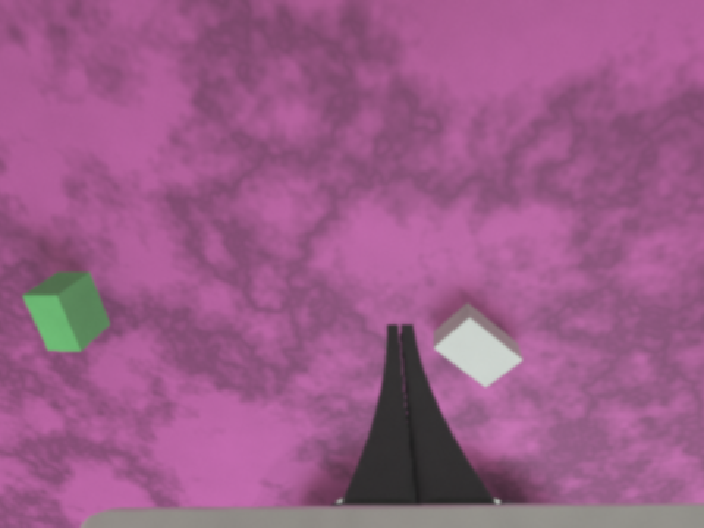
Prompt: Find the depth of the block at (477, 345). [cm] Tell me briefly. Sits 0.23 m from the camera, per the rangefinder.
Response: The block at (477, 345) sits 23 cm from the camera.

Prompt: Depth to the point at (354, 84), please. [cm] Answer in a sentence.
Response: In camera coordinates, the point at (354, 84) has a depth of 19.5 cm.

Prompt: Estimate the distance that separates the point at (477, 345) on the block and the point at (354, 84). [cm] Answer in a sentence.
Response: Measured point to point, the point at (477, 345) on the block and the point at (354, 84) are 13.8 cm apart.

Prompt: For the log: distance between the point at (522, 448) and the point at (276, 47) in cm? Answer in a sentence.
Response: The 3D distance between the point at (522, 448) and the point at (276, 47) comes to 25.9 cm.

